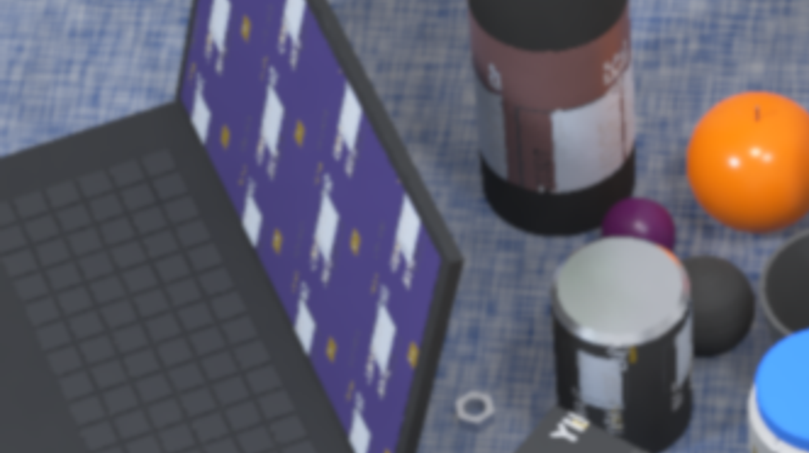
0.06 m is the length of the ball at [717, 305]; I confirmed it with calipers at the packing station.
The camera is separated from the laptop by 3.09 m.
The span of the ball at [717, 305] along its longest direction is 0.06 m.
